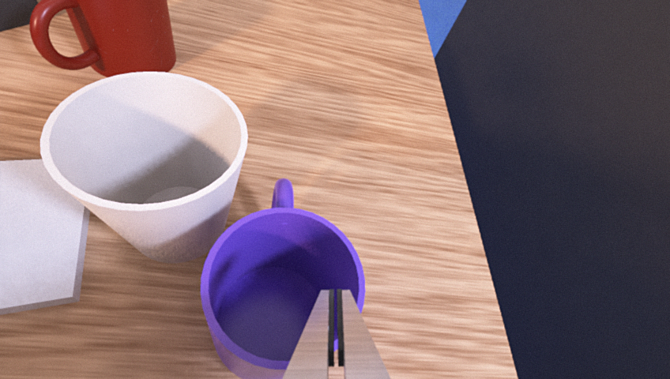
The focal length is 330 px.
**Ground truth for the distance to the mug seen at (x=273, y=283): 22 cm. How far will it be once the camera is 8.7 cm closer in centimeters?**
13.3

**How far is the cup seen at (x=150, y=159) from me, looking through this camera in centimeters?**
21.4

